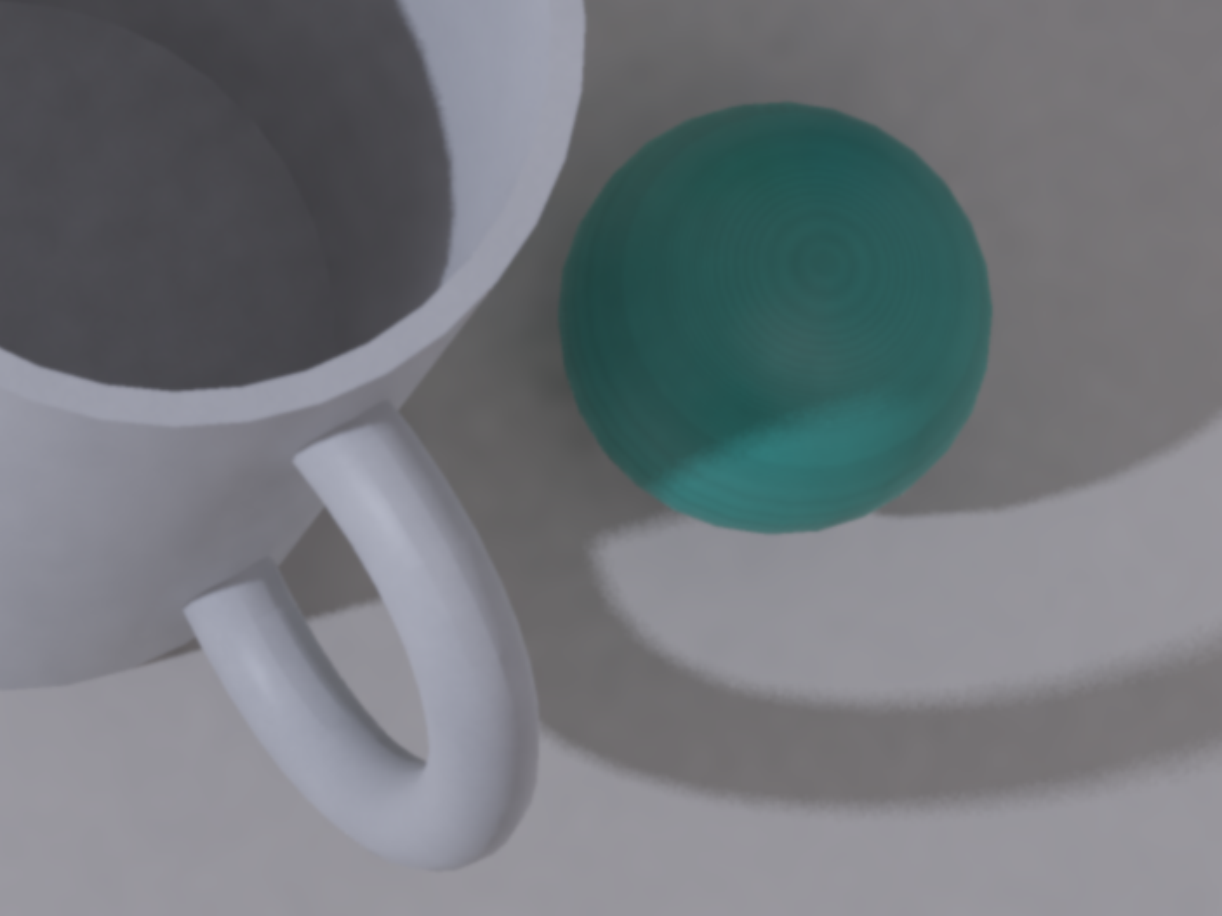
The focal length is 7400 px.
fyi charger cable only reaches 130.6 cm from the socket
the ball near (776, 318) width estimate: 4.2 cm.
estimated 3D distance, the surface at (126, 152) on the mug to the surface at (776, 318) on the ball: 7.3 cm.
